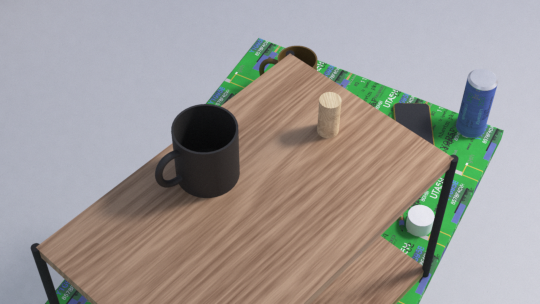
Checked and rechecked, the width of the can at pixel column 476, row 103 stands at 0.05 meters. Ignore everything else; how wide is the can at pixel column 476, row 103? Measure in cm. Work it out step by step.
True size: about 5.0 cm (as stated)
So the width is 5.0 cm.
